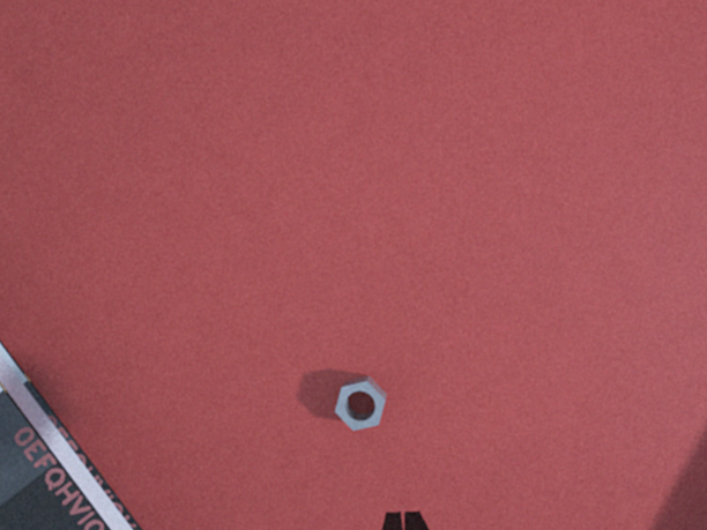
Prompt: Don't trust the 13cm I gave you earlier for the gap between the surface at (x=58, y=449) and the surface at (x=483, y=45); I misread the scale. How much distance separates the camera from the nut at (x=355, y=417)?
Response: 18.8cm.

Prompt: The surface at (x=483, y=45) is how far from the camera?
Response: 18.2cm.

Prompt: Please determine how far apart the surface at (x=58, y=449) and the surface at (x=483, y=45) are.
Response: 17cm.

